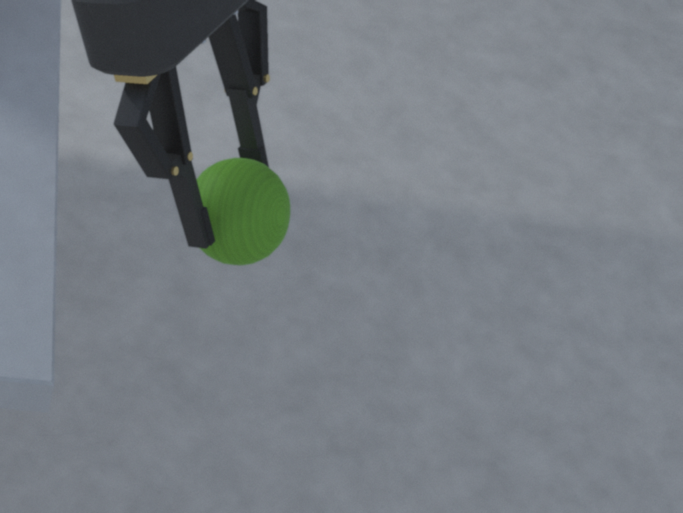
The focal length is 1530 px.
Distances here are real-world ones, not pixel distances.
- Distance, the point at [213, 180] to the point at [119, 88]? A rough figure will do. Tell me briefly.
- About 59 inches.
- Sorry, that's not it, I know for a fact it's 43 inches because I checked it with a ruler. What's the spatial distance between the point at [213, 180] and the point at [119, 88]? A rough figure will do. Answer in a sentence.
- You said it's 43 inches.
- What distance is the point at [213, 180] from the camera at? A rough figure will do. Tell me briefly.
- 24 inches.
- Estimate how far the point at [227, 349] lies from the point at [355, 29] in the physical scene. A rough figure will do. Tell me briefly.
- Straight line: 24 inches.
